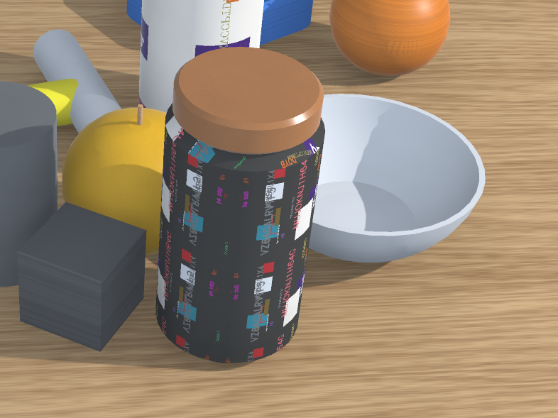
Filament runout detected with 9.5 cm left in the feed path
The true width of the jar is 6.4 cm.
